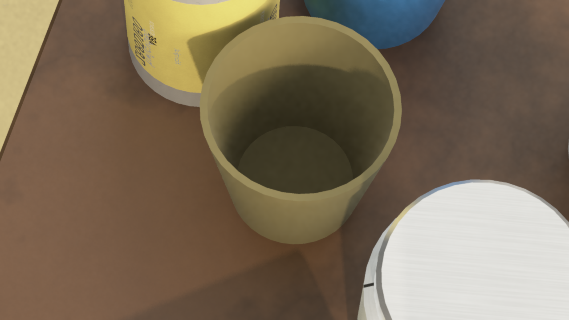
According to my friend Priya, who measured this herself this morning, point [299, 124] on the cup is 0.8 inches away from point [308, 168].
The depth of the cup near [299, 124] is 36.6 inches.
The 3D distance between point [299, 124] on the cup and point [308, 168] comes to 0.8 inches.
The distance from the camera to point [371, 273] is 32.3 inches.
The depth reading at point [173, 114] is 36.9 inches.
